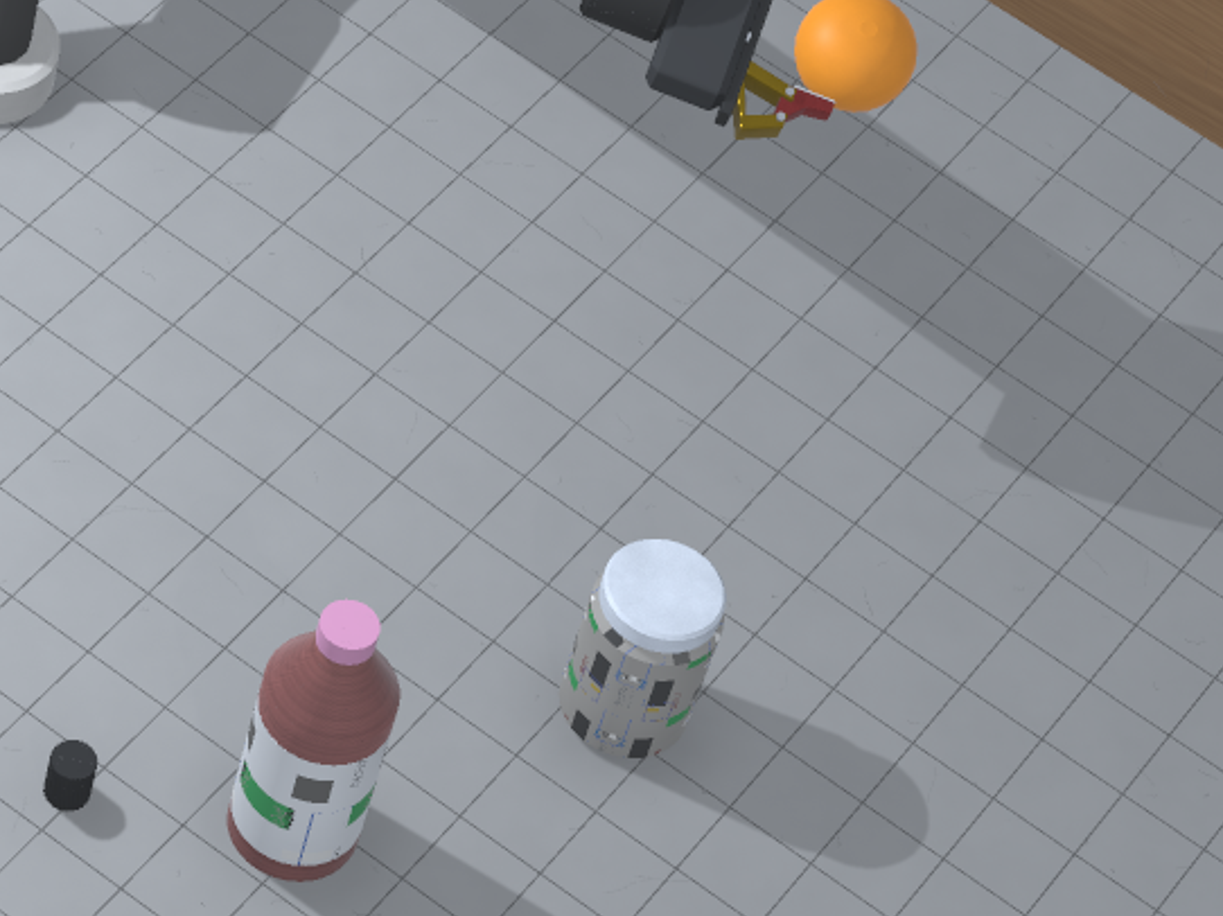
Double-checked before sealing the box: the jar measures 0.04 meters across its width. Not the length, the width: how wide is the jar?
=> 0.04 meters
